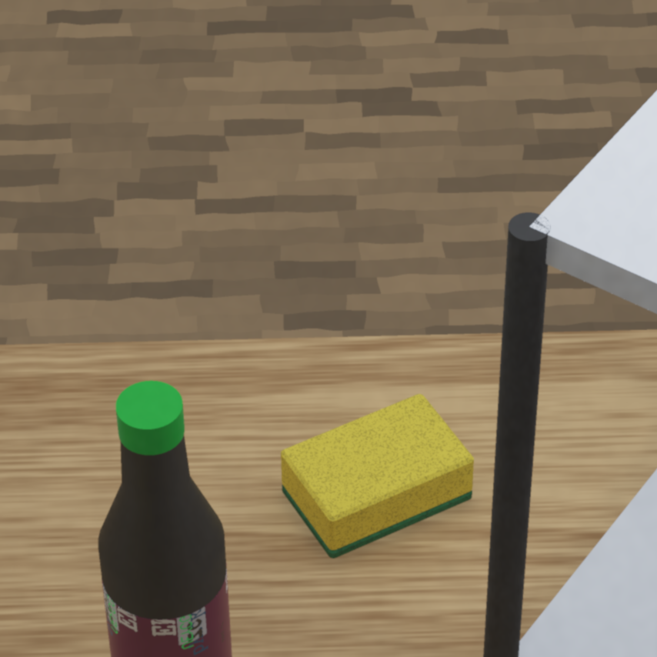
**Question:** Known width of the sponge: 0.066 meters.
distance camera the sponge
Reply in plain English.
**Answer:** The sponge has a depth from the camera of 1.313 meters.

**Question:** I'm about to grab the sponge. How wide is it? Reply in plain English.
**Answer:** The true width of the sponge is 0.066 meters.

